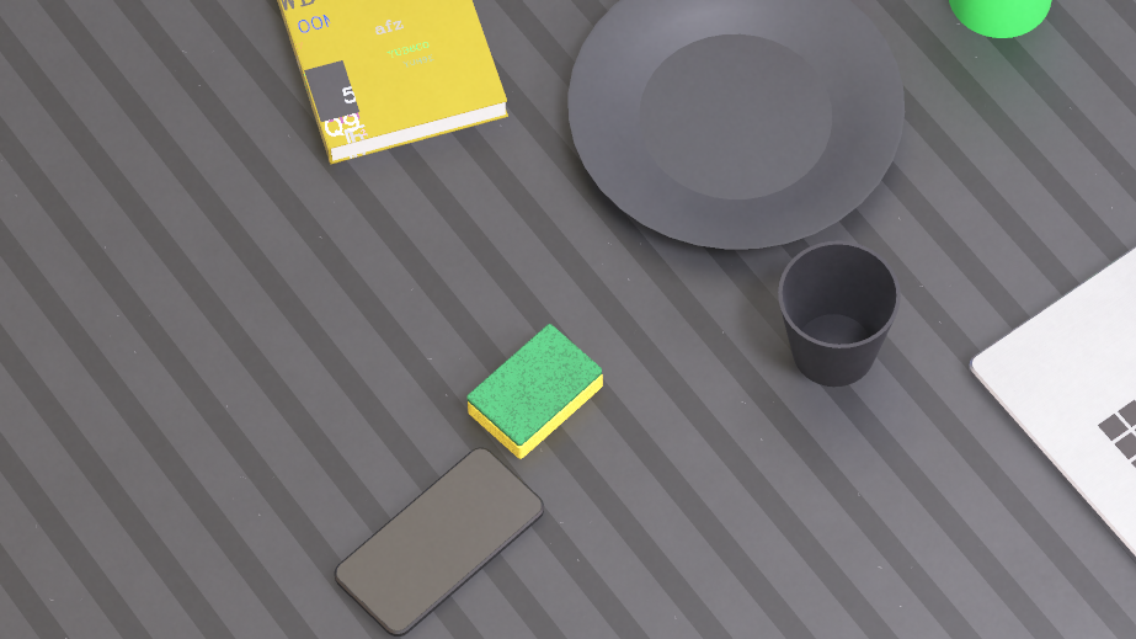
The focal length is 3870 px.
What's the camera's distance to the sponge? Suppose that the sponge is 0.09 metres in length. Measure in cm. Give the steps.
Real size ≈ 9.0 cm (from the question)
Edge pixels: (489, 431), (580, 350)
Apparent size = √((580 - 489)² + (431 - 350)²) = 122 px
Distance from the camera = focal length · real size / apparent size = 3870 · 9.0 / 122 = 285.5 cm
